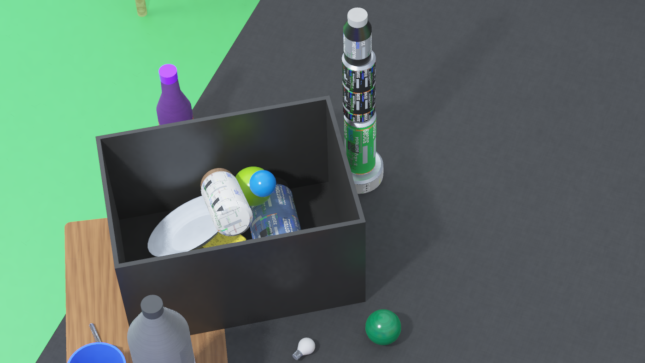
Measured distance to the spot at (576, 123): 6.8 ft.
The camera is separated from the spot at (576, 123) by 6.8 ft.
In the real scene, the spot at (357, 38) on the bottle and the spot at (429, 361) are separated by 1.4 ft, point to point.
